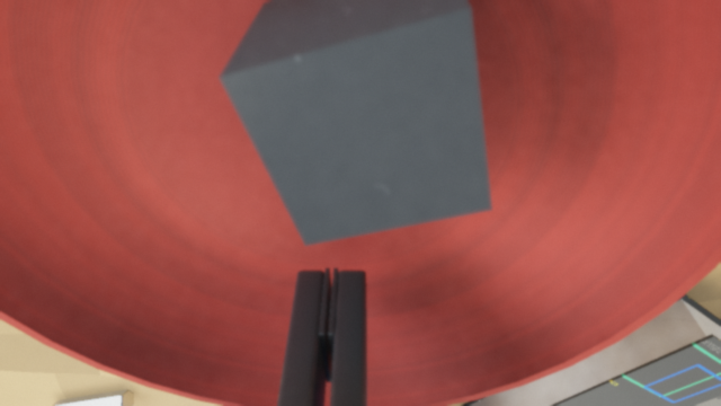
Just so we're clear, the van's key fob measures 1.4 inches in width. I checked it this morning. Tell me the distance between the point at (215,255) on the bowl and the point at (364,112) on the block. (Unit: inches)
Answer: 3.3
